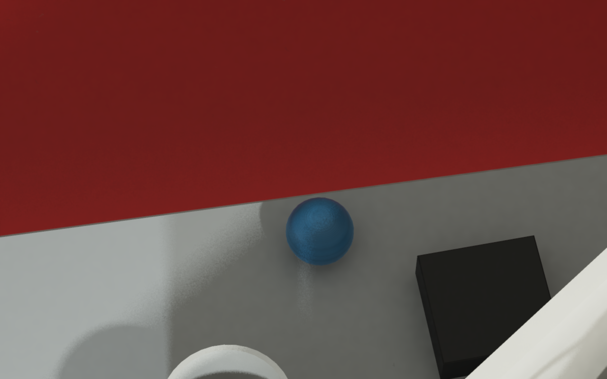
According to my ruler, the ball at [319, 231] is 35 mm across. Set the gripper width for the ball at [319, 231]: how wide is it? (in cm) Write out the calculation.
Physical size = 3.5 cm (your figure)
Answer: 3.5 cm
